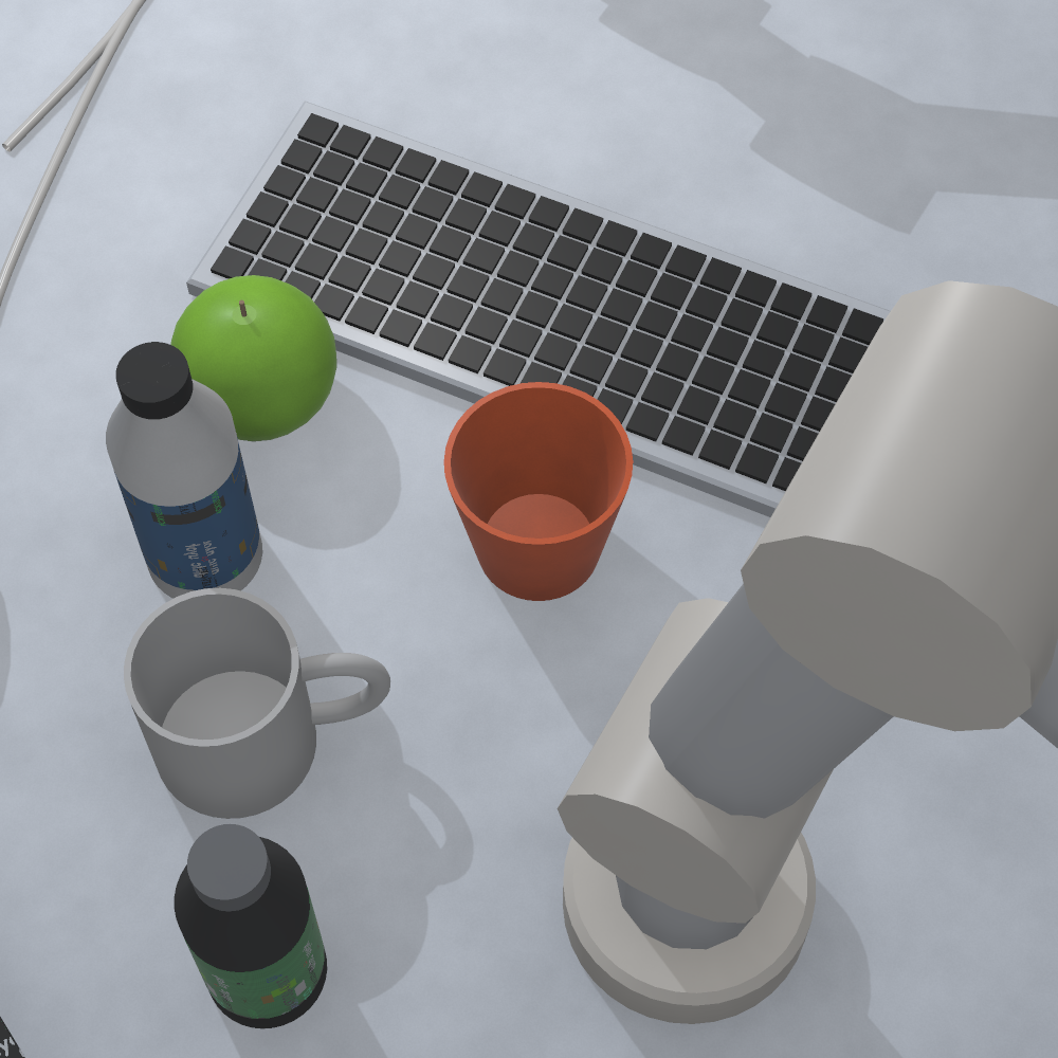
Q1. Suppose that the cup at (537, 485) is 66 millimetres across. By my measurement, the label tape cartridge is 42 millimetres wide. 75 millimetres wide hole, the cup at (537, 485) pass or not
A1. Yes.

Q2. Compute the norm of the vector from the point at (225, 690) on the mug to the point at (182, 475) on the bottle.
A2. The distance from the point at (225, 690) on the mug to the point at (182, 475) on the bottle is 97 millimetres.

